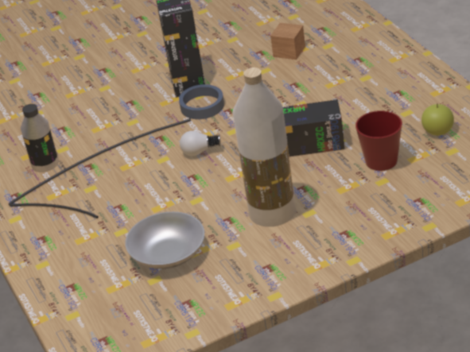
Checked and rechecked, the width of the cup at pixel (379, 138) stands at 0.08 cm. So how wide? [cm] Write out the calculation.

0.08 cm can't be right, so I'll go by the picture.
Depth ≈ 231.8 cm
Opposite edges: (359, 140), (399, 140)
Size in pixels = 399 - 359 = 40 px
Focal length ≈ 1240 px
Actual size = depth * size in pixels / focal length = 231.8 * 40 / 1240 = 7.5 cm
